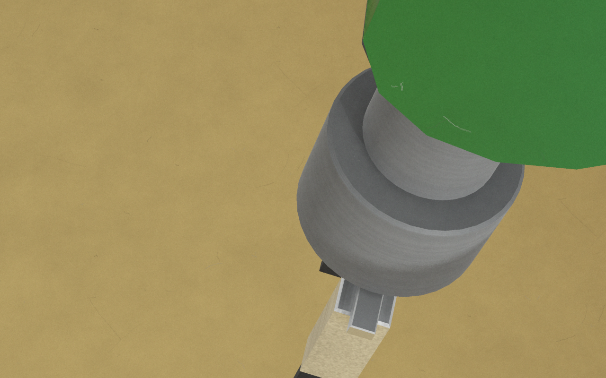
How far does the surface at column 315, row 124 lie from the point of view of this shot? It's about 181.4 cm away.
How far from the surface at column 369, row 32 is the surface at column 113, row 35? Estimated: 152.3 cm.
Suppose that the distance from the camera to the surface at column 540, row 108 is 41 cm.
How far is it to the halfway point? That comes to 20.5 cm.
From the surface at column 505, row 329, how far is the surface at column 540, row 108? Straight line: 127.1 cm.
